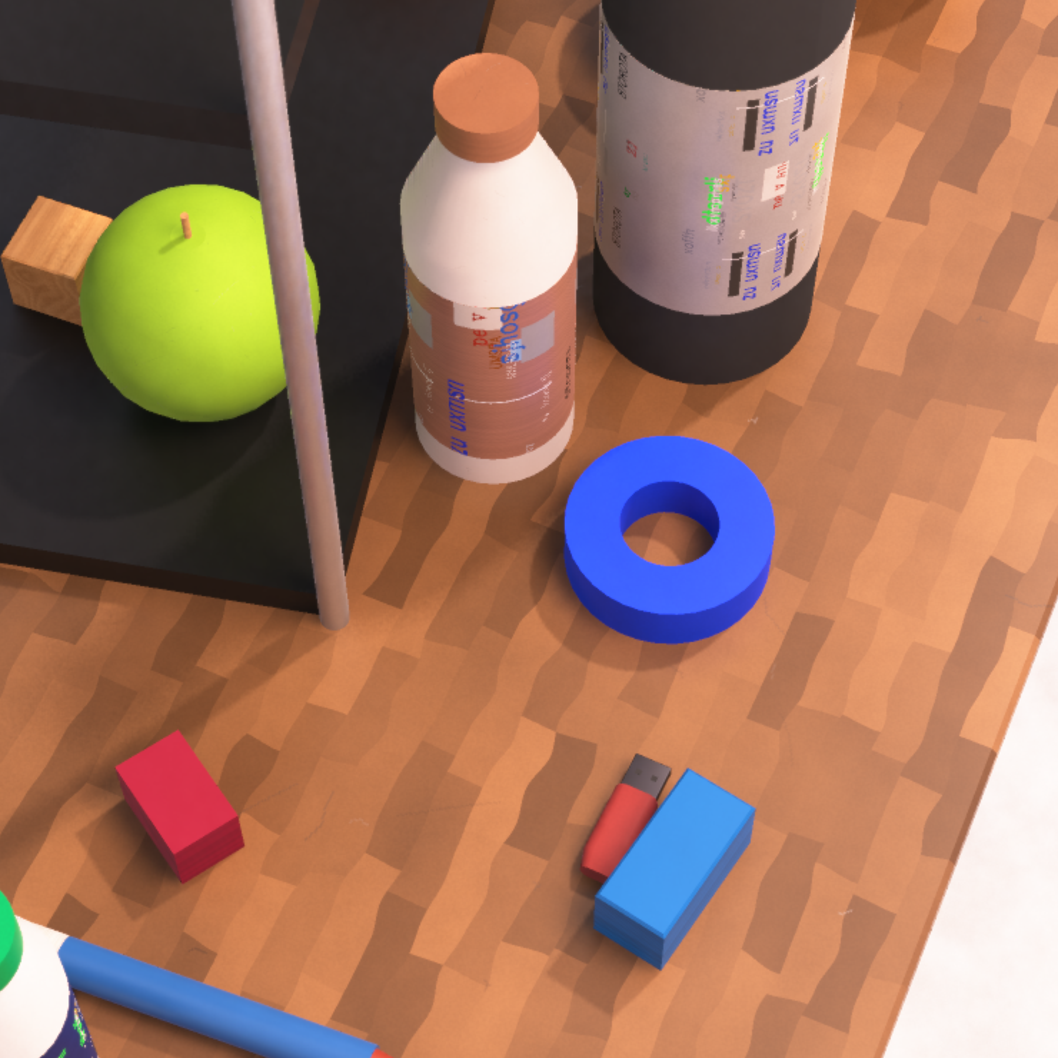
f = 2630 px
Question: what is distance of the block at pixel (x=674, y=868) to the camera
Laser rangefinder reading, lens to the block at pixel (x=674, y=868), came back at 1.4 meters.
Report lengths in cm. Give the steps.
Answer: Depth: about 140.0 cm (your figure)
No estimate is needed, so the answer is 140.0 cm.
